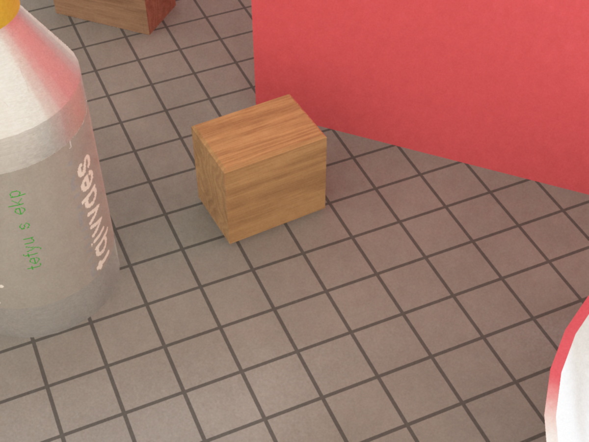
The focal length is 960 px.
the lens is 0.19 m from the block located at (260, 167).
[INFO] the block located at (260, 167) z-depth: 0.19 m
